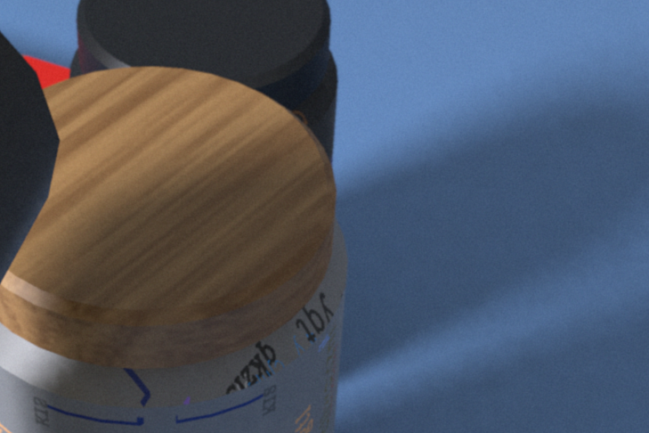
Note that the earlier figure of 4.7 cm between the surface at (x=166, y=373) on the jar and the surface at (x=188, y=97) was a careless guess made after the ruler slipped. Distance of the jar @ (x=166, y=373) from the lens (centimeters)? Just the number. 31.8
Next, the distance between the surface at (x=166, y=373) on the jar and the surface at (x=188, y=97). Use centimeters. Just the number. 6.1
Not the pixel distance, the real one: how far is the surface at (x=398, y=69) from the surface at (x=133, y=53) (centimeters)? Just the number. 20.1
